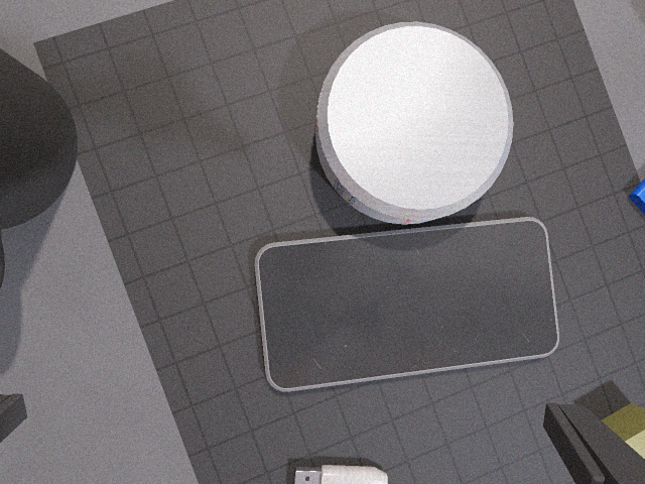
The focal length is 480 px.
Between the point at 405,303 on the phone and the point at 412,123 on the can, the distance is 82 millimeters.
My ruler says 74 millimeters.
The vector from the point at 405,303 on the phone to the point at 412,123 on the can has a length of 74 millimeters.
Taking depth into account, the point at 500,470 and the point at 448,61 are 175 millimeters apart.
